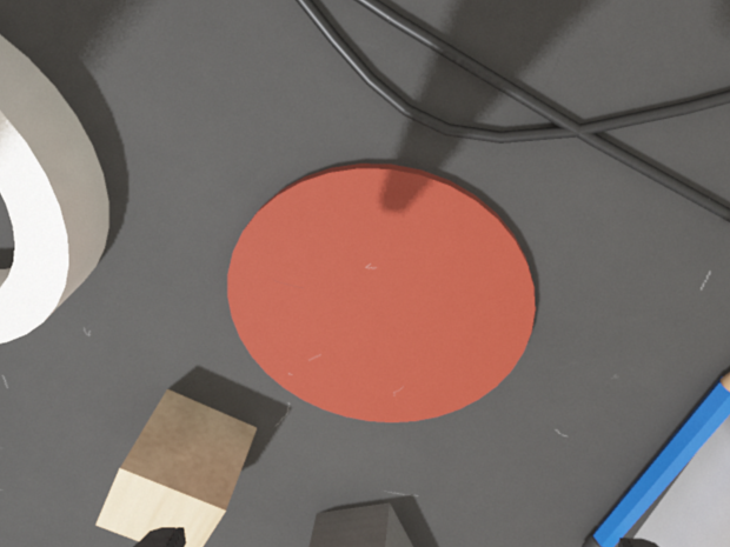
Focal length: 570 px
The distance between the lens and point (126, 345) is 22 centimetres.
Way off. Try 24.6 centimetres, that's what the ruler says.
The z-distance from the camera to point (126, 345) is 24.6 centimetres.
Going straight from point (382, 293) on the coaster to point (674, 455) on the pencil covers 13.9 centimetres.
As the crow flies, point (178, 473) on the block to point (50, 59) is 15.7 centimetres.
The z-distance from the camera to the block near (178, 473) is 22.9 centimetres.
